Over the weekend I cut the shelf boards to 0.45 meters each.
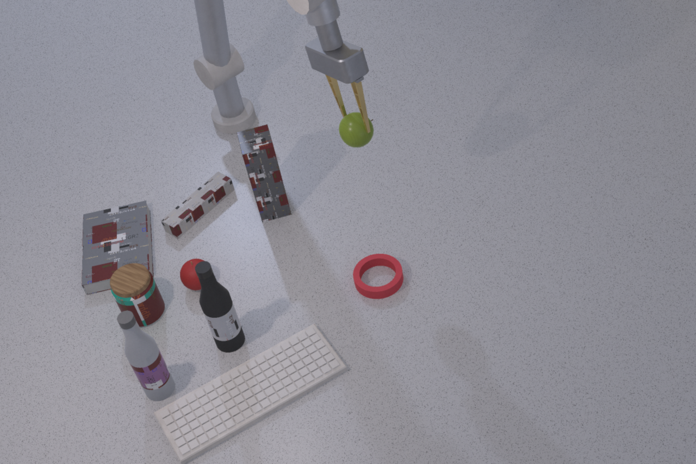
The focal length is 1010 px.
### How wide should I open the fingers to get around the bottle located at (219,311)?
0.06 meters

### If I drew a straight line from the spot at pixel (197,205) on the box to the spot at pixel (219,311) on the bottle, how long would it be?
0.41 meters

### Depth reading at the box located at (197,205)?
2.27 meters

